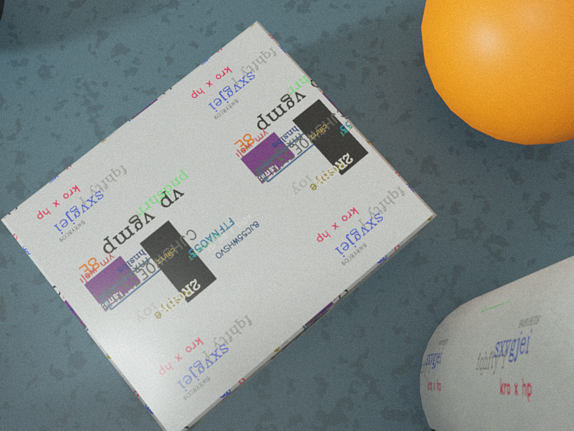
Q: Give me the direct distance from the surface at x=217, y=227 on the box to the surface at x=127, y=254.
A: Approximately 2.5 cm.
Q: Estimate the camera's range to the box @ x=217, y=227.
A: Approximately 18.8 cm.
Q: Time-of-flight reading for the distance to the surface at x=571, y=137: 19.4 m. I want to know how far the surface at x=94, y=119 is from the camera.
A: Approximately 22.4 cm.
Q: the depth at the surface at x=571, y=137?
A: I think there's been a mix-up: it looks like 19.4 cm, not 19.4 m.
